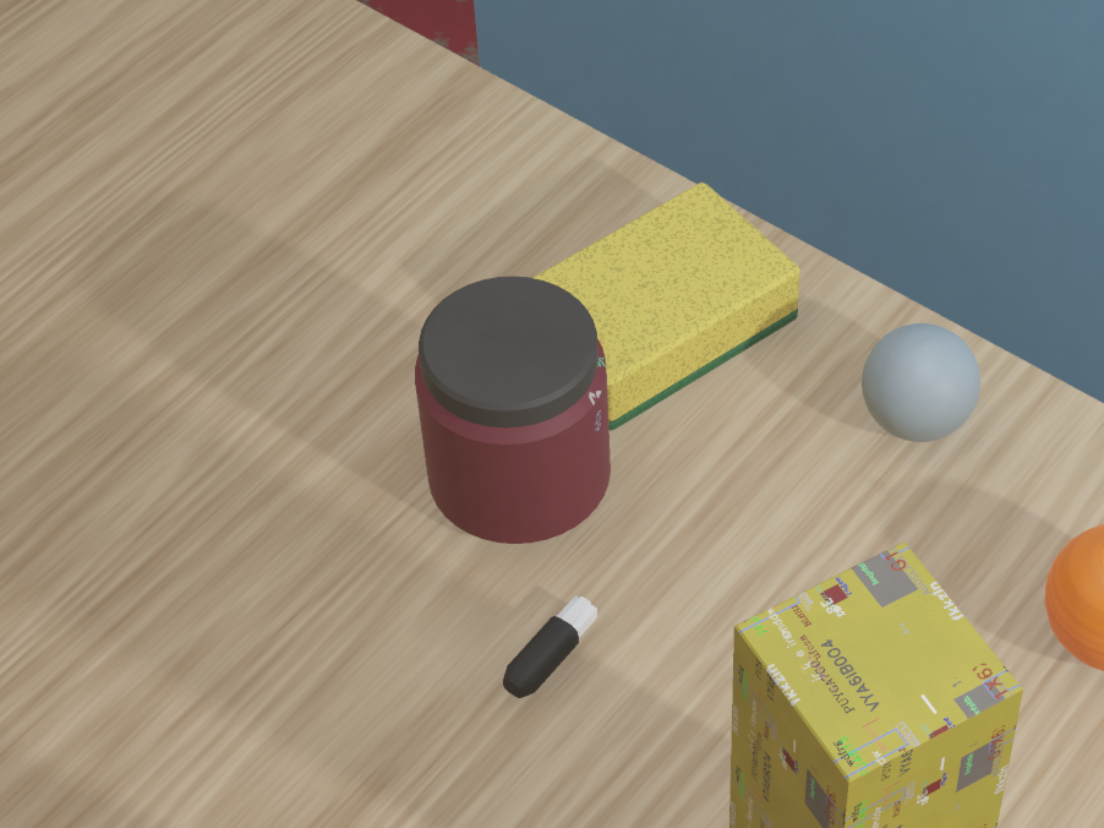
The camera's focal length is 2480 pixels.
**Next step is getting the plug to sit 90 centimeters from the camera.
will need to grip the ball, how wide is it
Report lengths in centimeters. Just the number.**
5.2

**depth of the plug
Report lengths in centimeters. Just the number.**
104.4

